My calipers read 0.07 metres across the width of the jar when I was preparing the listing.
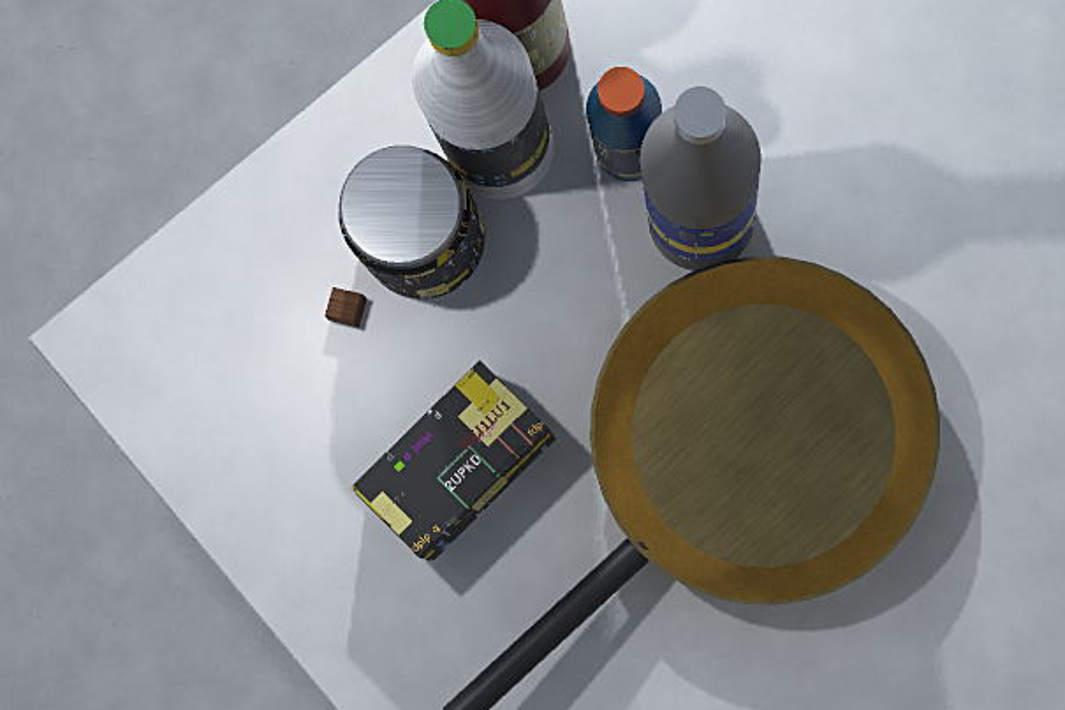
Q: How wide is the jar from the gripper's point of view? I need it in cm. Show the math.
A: True size = 7.0 cm, as given
Answer: 7.0 cm
